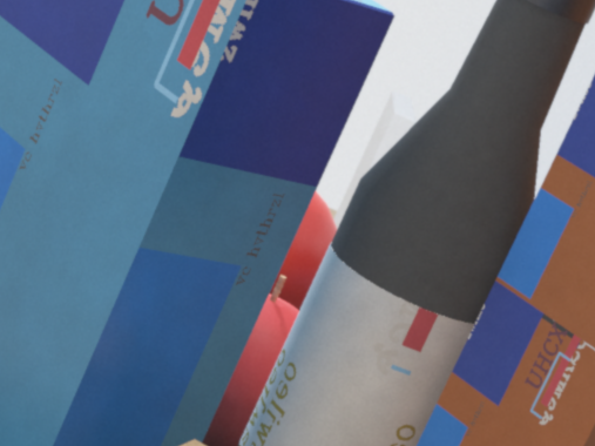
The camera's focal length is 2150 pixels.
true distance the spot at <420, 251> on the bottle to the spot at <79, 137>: 4.4 inches.
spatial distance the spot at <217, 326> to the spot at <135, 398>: 1.3 inches.
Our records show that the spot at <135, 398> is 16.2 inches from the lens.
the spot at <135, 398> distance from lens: 16.2 inches.
